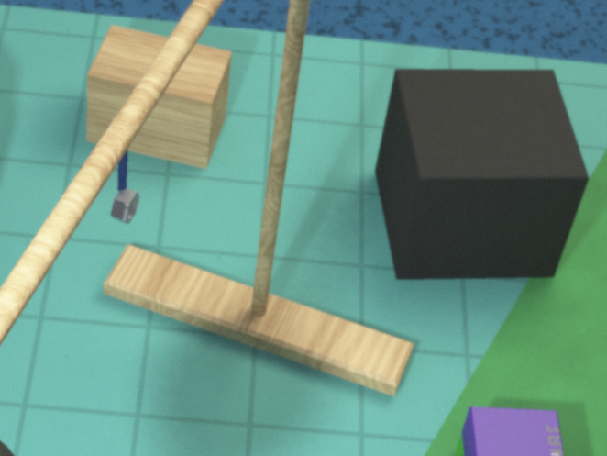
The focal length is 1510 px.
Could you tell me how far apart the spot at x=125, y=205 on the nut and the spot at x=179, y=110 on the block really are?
Roughly 372 millimetres.
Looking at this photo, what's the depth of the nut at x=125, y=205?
Roughly 458 millimetres.
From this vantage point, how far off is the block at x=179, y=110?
Roughly 825 millimetres.
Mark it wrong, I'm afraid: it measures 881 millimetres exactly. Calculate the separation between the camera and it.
881 millimetres.
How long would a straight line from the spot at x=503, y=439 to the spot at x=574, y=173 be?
Roughly 158 millimetres.
